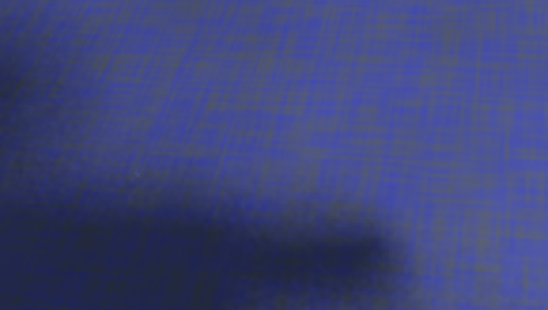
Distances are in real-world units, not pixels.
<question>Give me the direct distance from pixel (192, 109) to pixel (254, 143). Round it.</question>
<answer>4 centimeters</answer>
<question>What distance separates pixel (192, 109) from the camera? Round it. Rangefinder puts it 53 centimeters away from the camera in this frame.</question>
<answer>53 centimeters</answer>
